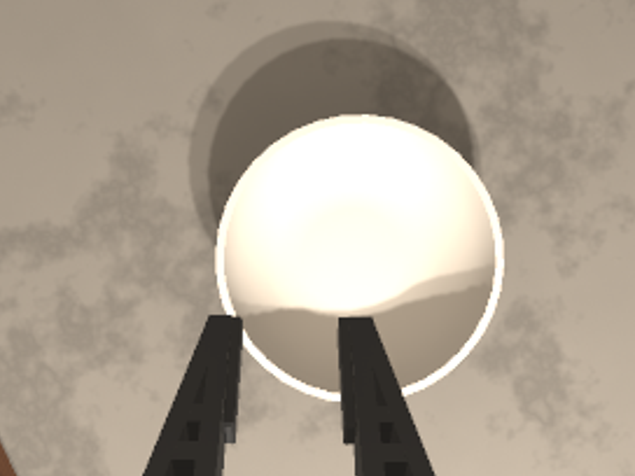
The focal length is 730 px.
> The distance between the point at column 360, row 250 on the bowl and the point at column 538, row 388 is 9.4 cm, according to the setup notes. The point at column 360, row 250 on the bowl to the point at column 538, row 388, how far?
9.4 cm.
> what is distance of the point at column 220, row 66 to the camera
30.1 cm.
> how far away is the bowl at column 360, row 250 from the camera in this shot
29.9 cm.
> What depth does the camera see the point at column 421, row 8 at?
30.7 cm.
